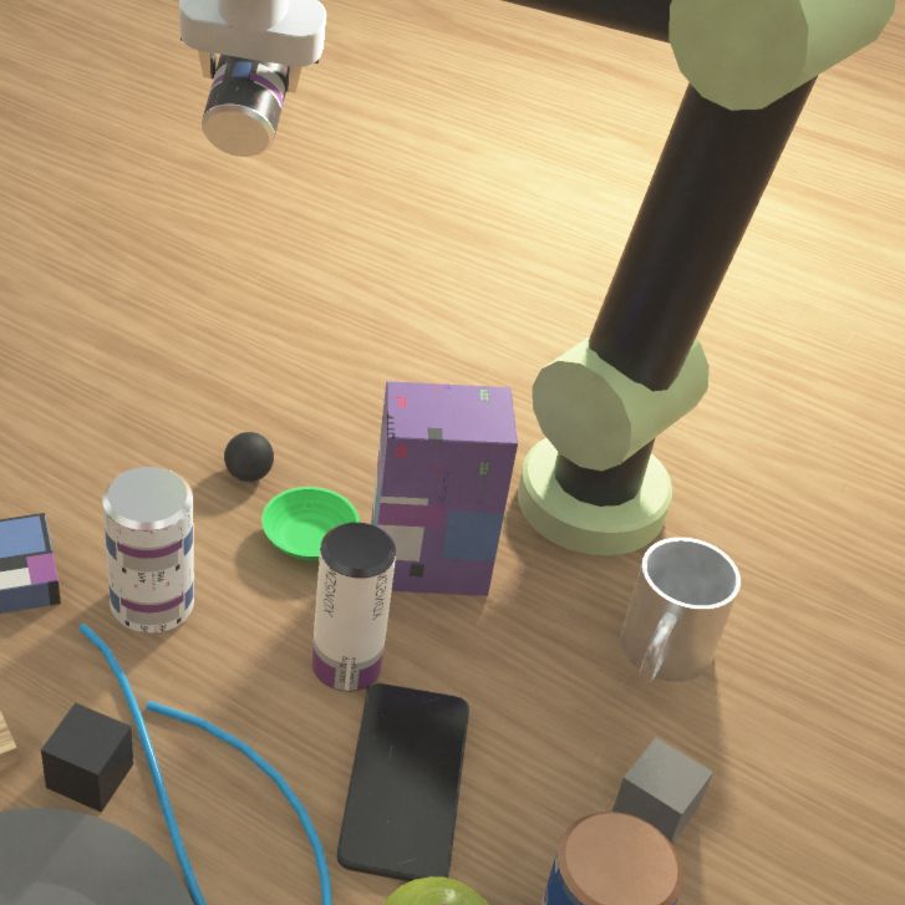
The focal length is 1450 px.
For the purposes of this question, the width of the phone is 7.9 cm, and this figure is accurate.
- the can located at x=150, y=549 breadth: 6.7 cm
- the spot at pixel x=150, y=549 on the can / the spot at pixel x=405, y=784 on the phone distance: 25.9 cm
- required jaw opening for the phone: 7.9 cm
